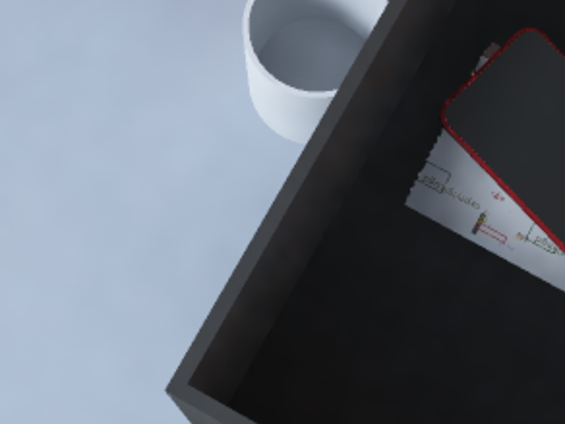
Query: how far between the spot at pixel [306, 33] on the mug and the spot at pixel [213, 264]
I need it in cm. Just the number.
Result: 14
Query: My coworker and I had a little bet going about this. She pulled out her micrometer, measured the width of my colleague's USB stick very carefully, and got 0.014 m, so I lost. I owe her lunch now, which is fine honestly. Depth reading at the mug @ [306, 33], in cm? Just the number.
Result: 93.9
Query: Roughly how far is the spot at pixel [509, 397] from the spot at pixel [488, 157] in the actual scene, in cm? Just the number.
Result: 14.3
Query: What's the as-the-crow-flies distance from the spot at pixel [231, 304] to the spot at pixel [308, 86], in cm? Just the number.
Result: 26.8
